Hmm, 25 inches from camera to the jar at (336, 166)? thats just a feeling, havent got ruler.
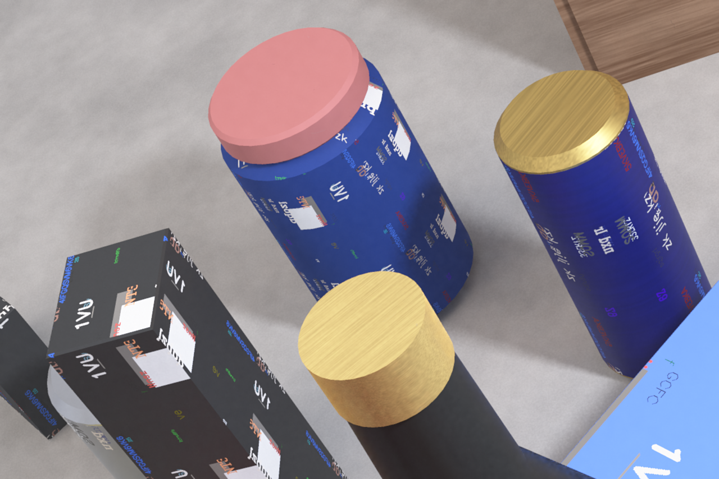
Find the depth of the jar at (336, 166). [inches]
29 inches
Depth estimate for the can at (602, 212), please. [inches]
26 inches
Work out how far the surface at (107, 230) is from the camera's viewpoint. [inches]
38 inches
